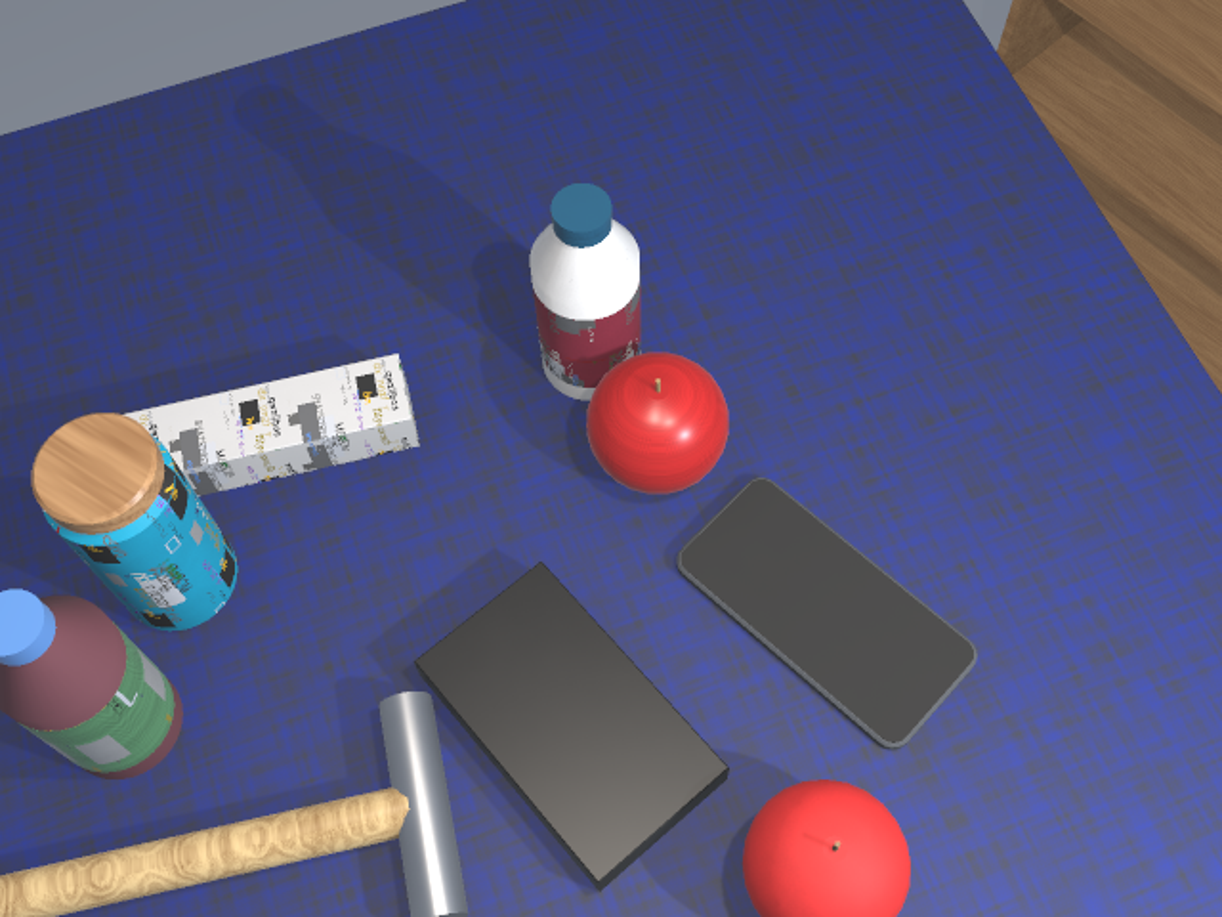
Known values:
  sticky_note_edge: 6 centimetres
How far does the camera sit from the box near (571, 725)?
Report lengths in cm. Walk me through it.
Actual size ≈ 8.4 cm
Opposite edges: (506, 776), (634, 664)
Size in pixels = √((634 − 506)² + (776 − 664)²) = 170 px
Focal length ≈ 1410 px
Depth = focal length × actual size ÷ size in pixels = 1410 × 8.4 ÷ 170 = 69.7 cm
